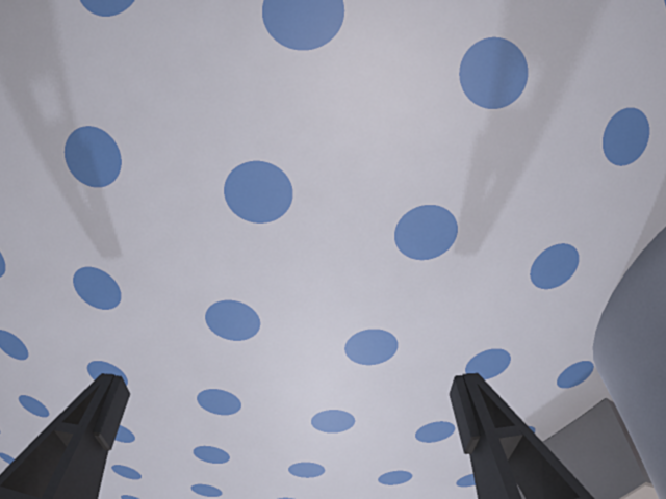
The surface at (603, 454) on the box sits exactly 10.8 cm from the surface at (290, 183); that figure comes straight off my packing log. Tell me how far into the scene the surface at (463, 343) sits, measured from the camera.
8.6 cm
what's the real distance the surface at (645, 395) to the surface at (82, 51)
11.4 cm
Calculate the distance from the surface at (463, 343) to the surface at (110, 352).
7.7 cm
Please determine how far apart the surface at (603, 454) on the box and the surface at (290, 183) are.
10.8 cm
